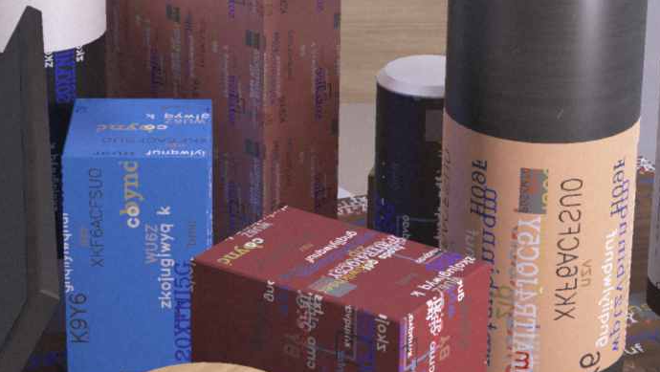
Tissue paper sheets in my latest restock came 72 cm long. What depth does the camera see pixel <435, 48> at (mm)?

About 3703 millimeters

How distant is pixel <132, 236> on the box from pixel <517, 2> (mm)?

About 216 millimeters

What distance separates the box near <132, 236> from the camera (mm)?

About 1100 millimeters

